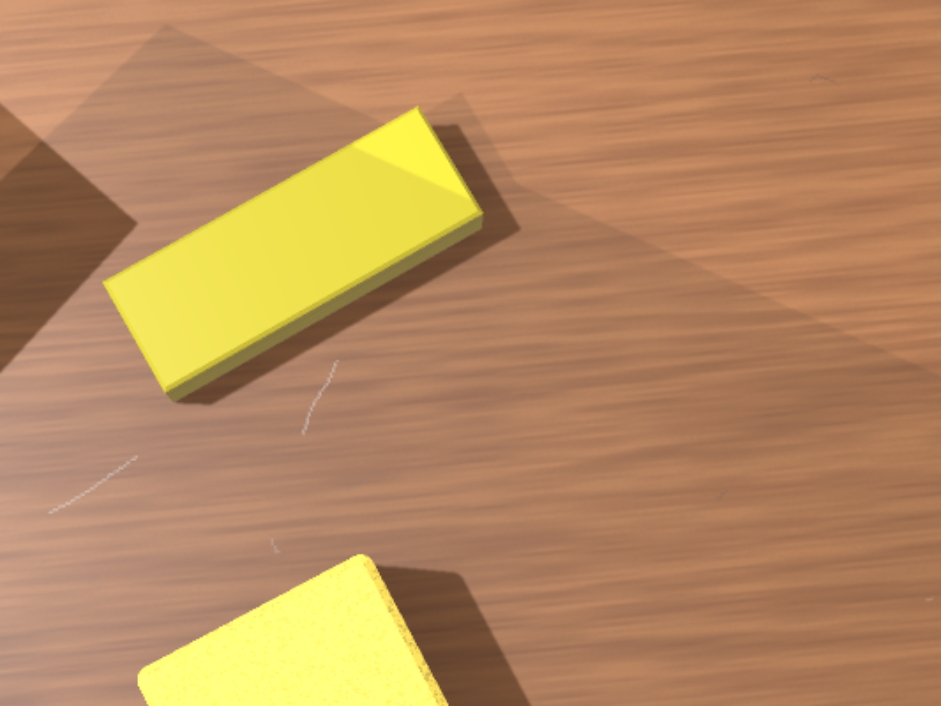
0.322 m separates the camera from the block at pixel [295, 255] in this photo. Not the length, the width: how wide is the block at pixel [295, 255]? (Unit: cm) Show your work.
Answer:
Depth = 32.2 cm, as given
Edges: (261, 192), (330, 314)
Size in the image = sqrt((330 - 261)^2 + (314 - 192)^2) = 140 px
Focal length: about 1720 px
Physical size = depth * size in the image / focal length = 32.2 * 140 / 1720 = 2.6 cm
